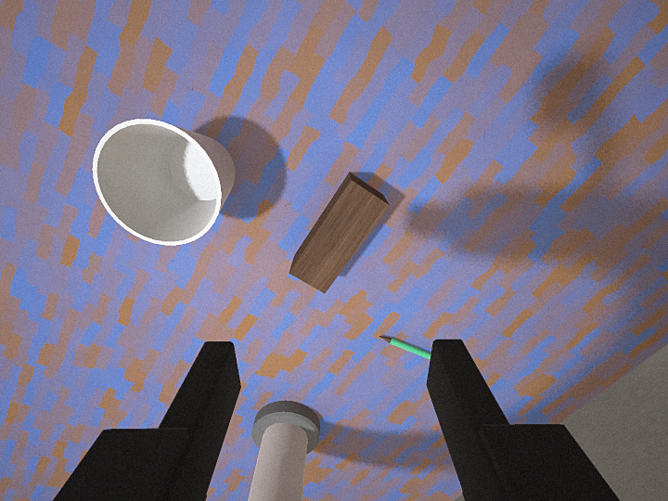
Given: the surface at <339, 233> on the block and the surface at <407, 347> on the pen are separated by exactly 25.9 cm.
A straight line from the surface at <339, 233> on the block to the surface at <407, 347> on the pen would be 25.9 cm long.
